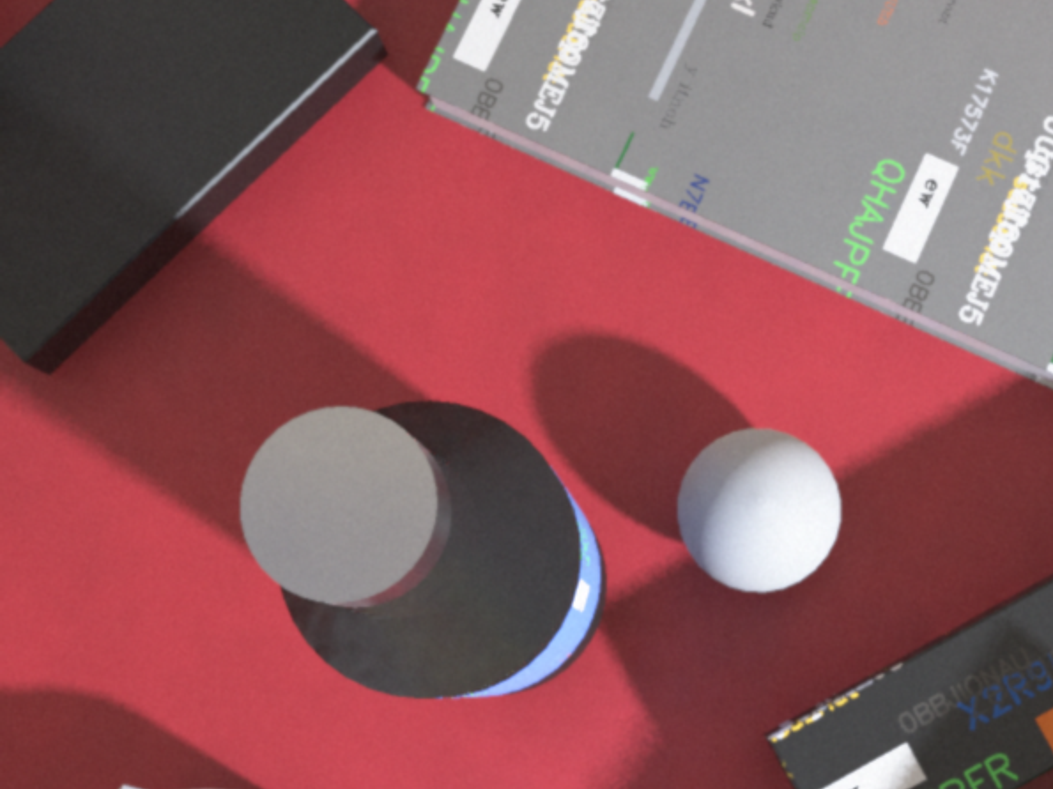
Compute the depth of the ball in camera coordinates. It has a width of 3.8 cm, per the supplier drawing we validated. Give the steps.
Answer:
Physical span ≈ 3.8 cm (your figure)
Endpoints: (678, 509), (839, 509)
Span in pixels = 839 - 678 = 161 px
Focal length ≈ 1900 px
Depth = focal length · physical span / span in pixels = 1900 · 3.8 / 161 = 44.8 cm
